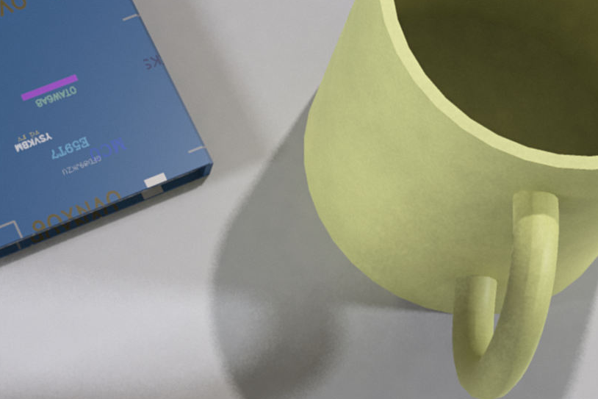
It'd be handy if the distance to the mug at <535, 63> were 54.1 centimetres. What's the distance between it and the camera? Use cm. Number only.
60.4
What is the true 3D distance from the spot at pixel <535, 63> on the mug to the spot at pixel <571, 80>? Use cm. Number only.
1.1
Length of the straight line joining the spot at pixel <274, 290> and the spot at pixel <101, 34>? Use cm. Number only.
7.9
